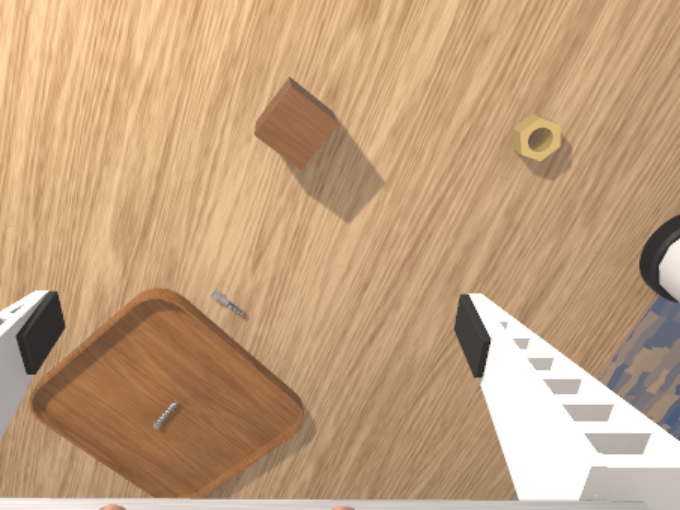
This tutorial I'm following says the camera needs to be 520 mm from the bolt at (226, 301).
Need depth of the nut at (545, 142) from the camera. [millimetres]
about 471 mm
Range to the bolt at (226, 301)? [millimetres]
about 508 mm
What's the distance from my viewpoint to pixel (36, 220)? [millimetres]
about 459 mm
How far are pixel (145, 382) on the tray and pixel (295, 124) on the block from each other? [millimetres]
about 316 mm
